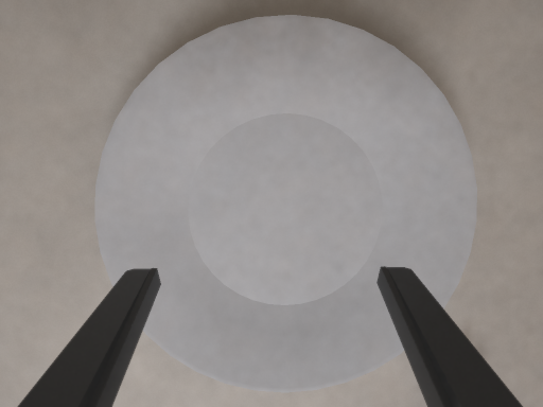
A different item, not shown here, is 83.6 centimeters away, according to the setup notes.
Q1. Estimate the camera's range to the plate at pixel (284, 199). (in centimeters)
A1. 18.8

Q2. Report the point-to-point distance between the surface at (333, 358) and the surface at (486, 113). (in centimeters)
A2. 17.4

